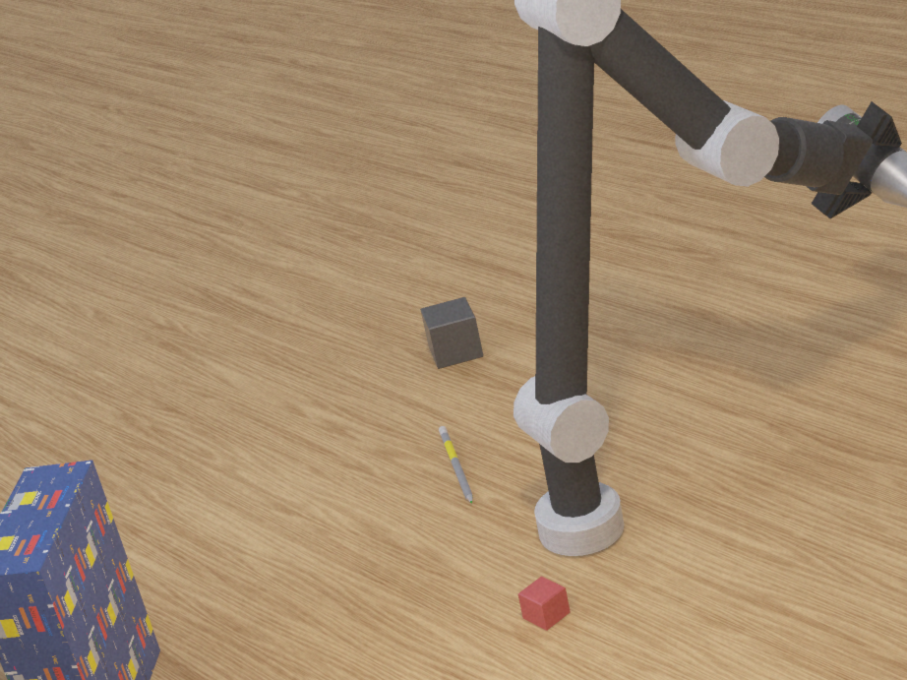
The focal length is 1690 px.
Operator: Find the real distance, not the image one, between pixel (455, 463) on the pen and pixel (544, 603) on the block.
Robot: 0.9 feet
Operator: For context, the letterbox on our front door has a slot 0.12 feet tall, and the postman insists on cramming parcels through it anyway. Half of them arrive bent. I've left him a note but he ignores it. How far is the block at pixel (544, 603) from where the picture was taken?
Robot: 4.7 feet
